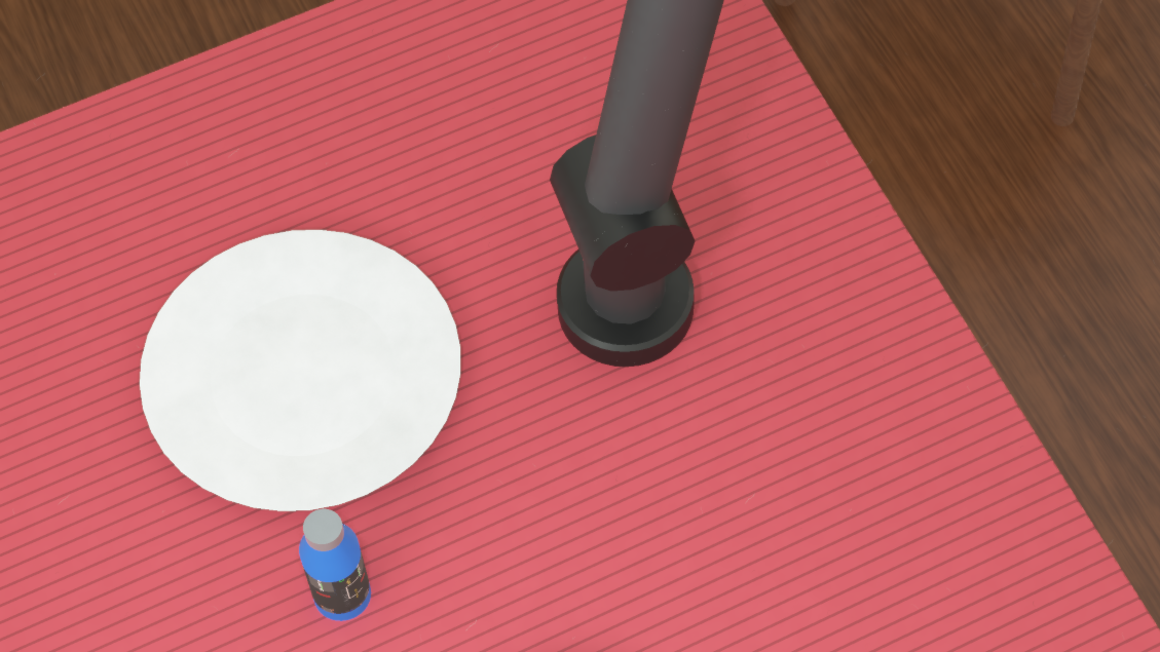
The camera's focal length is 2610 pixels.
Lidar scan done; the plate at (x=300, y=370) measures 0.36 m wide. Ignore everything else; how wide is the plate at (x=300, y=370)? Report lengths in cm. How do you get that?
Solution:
Real size = 36.0 cm (as stated)
There's nothing to calculate: the width is 36.0 cm.
